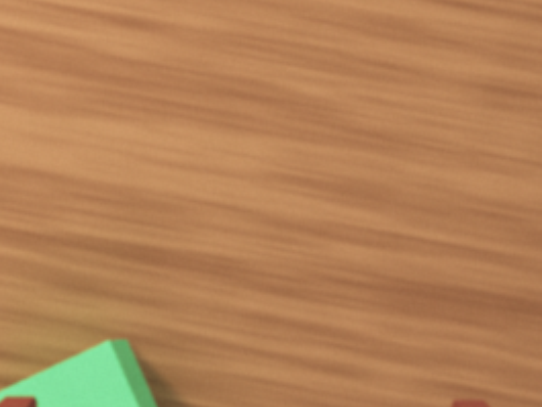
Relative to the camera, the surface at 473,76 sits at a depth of 28.7 cm.
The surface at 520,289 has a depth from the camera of 27.9 cm.
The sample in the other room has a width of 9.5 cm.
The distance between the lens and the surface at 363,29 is 28.8 cm.
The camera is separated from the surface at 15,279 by 27.5 cm.
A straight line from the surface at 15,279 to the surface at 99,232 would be 2.8 cm long.
